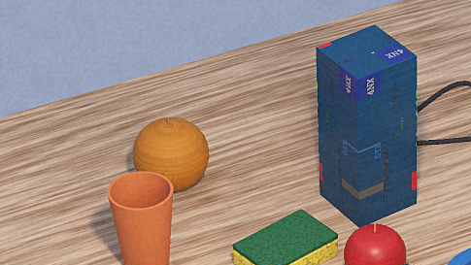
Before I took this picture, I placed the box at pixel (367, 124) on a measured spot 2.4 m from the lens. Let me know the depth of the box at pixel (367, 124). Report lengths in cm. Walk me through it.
Distance from the camera = 240.0 cm (given)
There's nothing to calculate: the depth is 240.0 cm.
